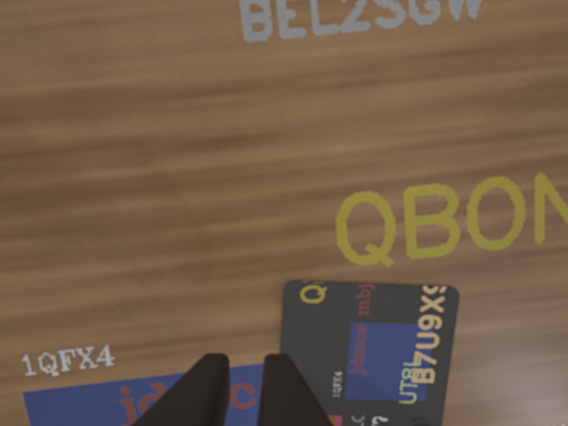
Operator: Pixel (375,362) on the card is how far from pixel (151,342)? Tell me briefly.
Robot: Just about 69 mm.
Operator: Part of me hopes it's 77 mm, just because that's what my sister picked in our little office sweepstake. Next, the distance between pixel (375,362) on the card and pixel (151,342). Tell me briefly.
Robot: That's roughly 69 mm.
